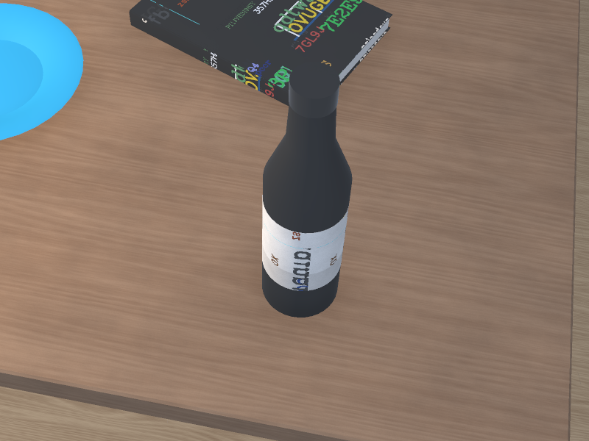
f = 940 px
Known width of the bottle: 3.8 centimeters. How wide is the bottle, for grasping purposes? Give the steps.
Real size: about 3.8 cm (from the question)
Answer: 3.8 cm
